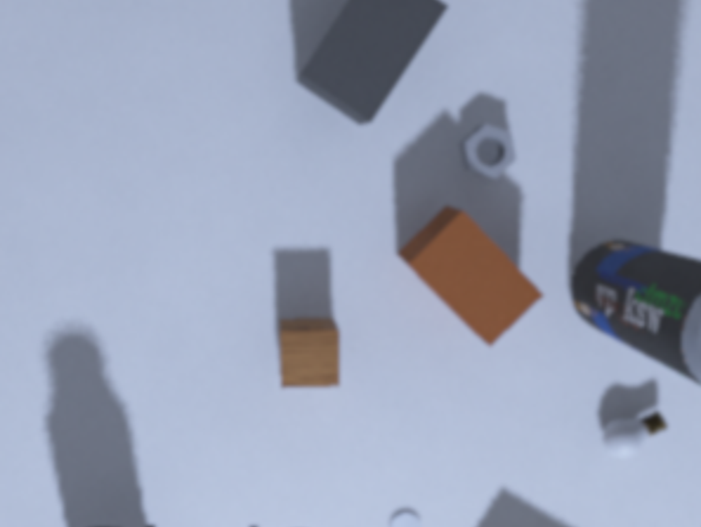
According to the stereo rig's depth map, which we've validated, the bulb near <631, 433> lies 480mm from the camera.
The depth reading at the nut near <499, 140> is 459mm.
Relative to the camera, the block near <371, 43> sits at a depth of 404mm.
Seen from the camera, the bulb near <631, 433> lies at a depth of 480mm.
